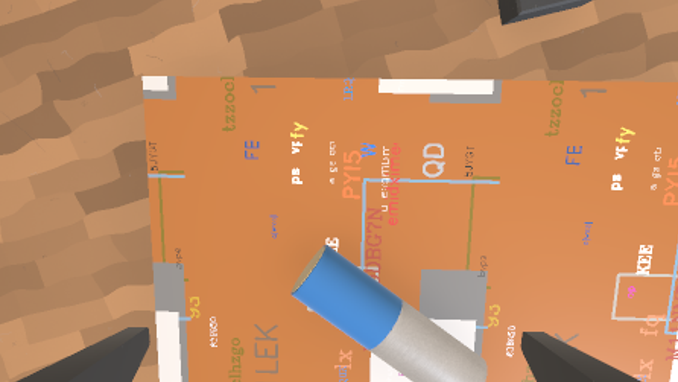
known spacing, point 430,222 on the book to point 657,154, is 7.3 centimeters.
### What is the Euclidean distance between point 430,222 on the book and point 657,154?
7.3 centimeters

